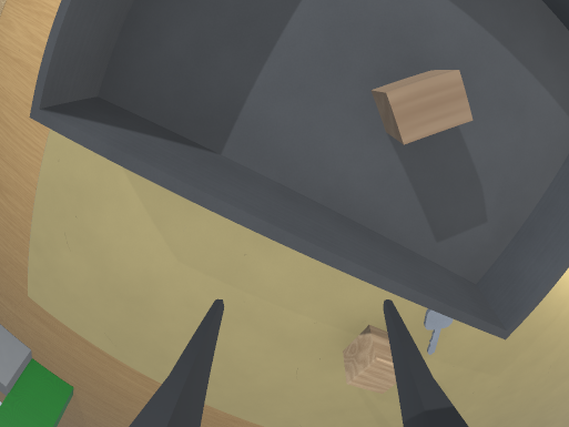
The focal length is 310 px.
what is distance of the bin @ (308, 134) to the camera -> 15.2 centimetres
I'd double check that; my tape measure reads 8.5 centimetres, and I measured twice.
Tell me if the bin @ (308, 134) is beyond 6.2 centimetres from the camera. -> Yes
